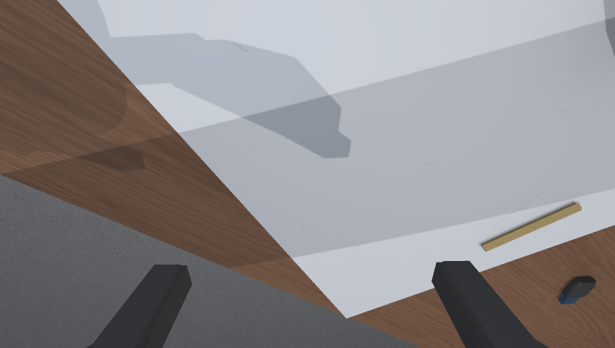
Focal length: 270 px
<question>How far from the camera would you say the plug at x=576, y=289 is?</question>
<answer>224 millimeters</answer>
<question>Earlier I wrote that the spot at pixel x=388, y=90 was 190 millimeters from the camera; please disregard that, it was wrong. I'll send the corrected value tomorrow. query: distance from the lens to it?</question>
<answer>125 millimeters</answer>
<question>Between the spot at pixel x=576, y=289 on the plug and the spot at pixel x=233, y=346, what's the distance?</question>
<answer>2284 millimeters</answer>
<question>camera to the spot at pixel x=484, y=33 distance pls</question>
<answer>115 millimeters</answer>
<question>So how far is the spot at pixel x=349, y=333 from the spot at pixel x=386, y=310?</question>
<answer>2108 millimeters</answer>
